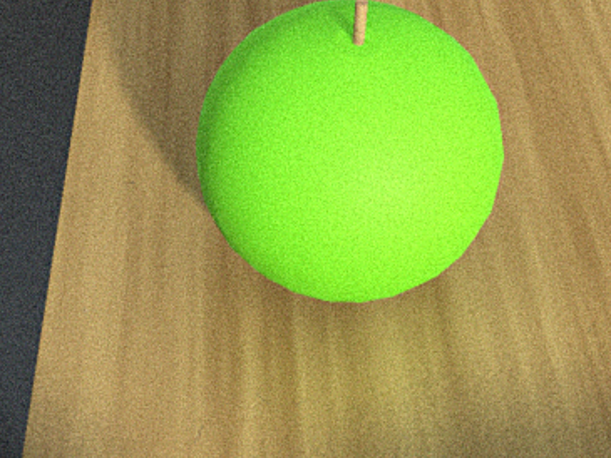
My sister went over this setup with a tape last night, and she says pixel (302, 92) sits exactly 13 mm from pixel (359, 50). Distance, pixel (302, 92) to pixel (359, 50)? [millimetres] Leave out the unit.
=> 13
